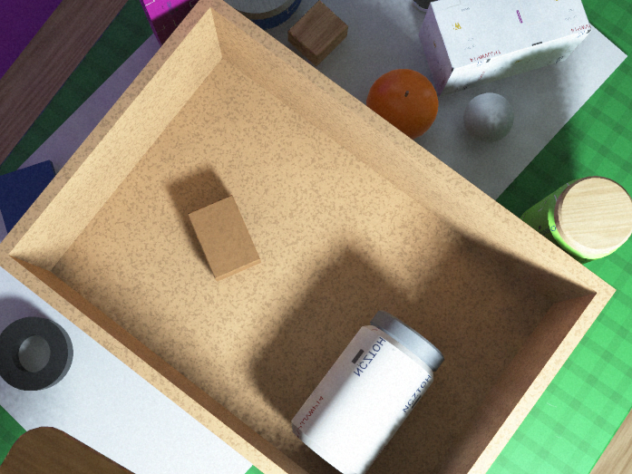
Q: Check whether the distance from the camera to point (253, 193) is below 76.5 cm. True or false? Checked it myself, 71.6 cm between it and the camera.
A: true
